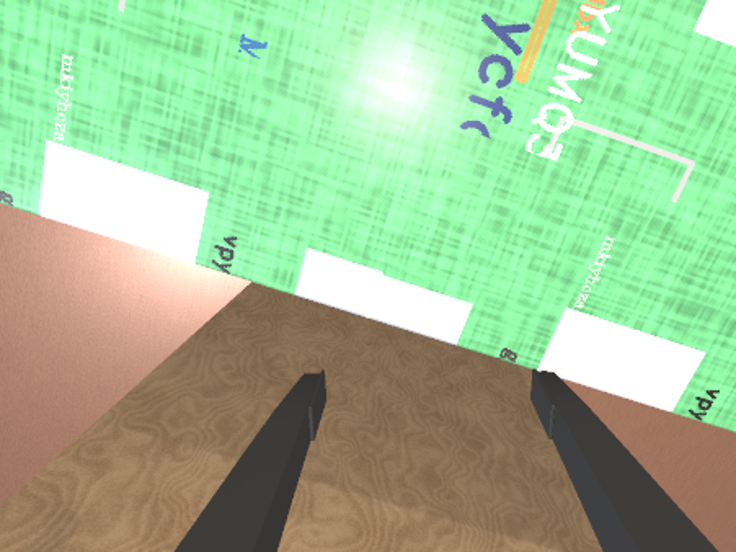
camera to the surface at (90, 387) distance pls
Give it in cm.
143.5 cm from the camera.
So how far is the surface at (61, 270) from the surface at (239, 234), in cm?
About 134.1 cm.
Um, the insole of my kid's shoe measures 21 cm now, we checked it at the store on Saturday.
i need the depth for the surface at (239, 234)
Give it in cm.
It's about 22.7 cm away.
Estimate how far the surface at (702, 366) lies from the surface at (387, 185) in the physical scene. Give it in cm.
I'd say 19.9 cm.
